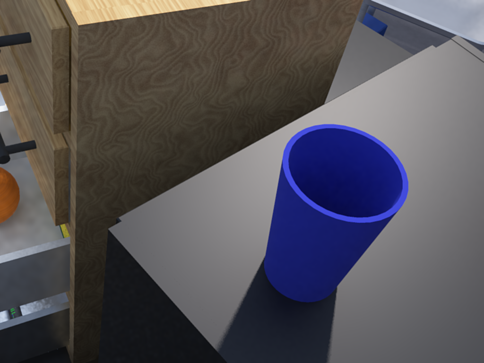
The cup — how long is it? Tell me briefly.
Somewhere around 10.2 cm.
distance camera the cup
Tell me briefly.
It's roughly 40.1 cm from the lens.
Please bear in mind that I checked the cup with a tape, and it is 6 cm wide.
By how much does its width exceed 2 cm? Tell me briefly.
That comes to 4 cm.
